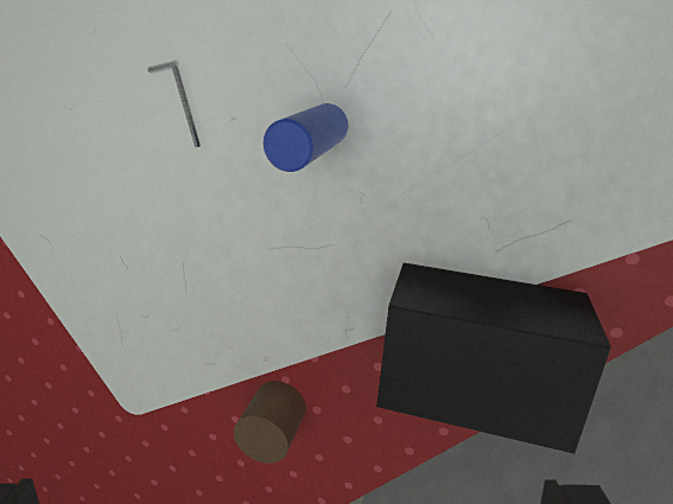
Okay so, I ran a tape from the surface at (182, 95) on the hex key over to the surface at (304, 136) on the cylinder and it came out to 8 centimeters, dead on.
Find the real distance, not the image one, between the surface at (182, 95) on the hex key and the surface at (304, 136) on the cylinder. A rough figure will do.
8 centimeters
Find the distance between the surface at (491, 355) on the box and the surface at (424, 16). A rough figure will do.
12 centimeters
